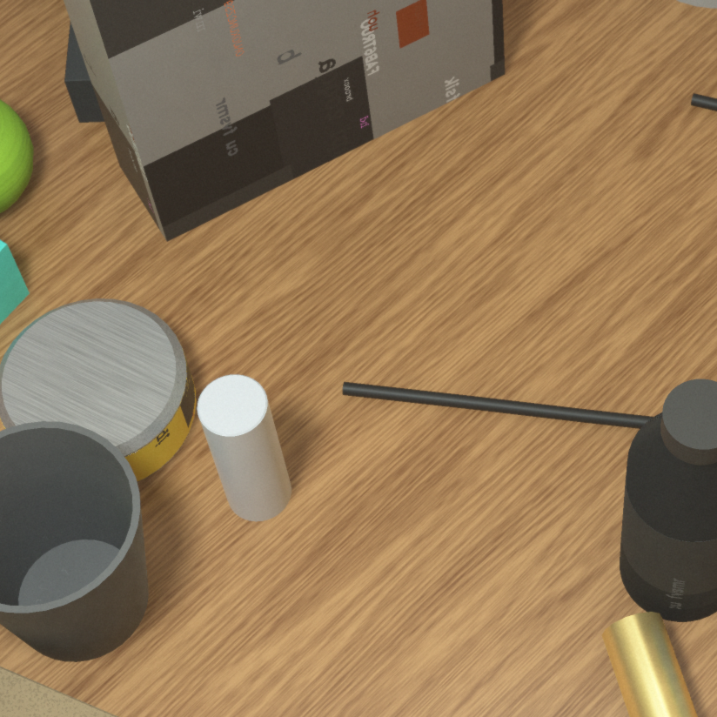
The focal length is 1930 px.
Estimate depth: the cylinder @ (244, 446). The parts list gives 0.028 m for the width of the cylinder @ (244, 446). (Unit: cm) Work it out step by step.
Real span = 2.8 cm (your figure)
Edges: (213, 458), (277, 437)
Span in the image = √((277 - 213)² + (458 - 437)²) = 67 px
Depth = focal length · real span / span in the image = 1930 · 2.8 / 67 = 80.7 cm
